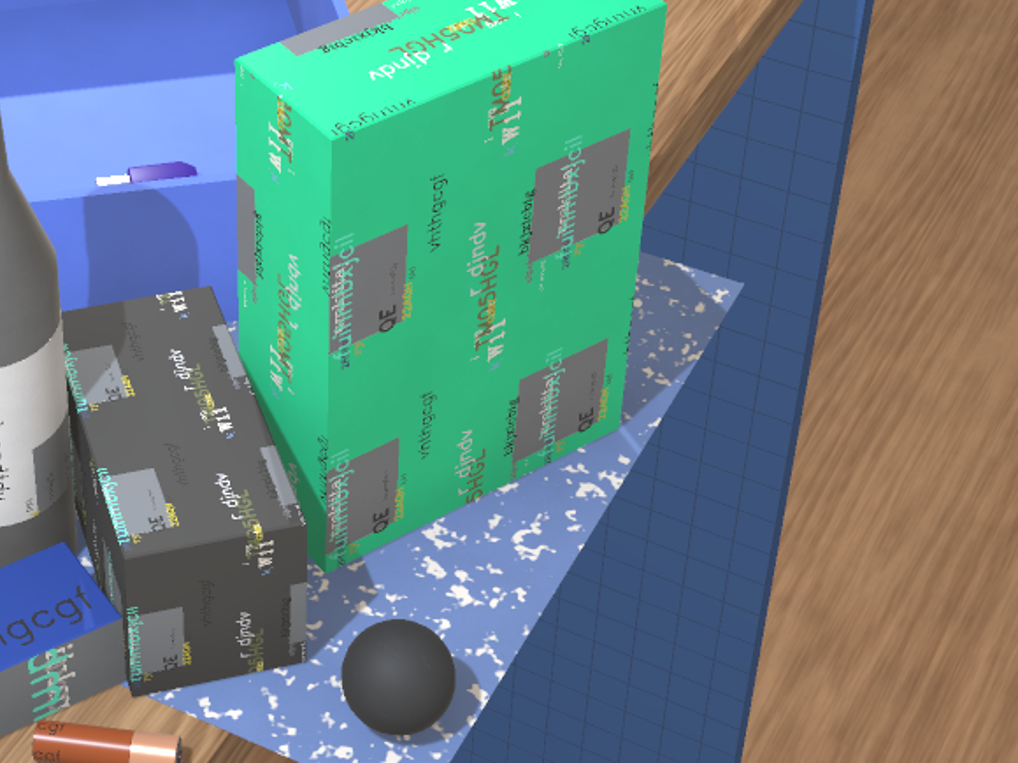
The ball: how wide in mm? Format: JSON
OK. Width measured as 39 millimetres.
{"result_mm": 39}
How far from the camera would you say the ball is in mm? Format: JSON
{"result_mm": 827}
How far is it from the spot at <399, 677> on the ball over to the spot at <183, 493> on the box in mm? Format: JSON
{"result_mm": 97}
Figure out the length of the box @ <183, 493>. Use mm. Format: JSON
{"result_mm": 149}
